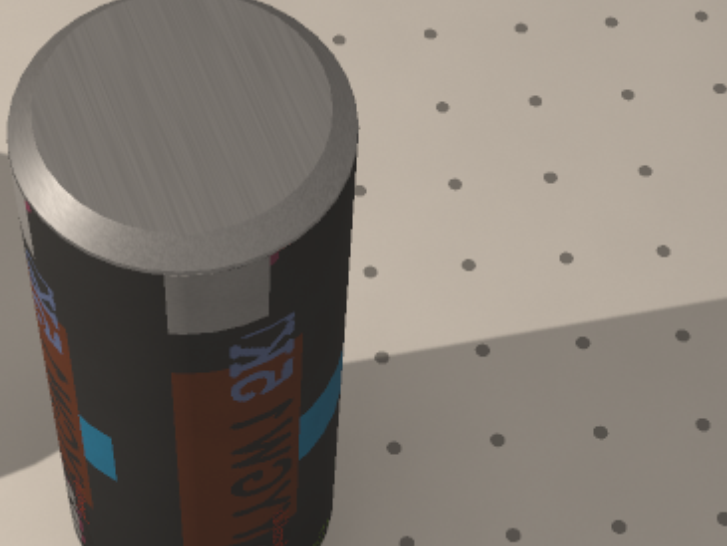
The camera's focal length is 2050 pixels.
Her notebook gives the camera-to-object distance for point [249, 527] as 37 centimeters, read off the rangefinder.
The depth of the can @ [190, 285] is 29.7 centimeters.
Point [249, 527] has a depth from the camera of 37 centimeters.
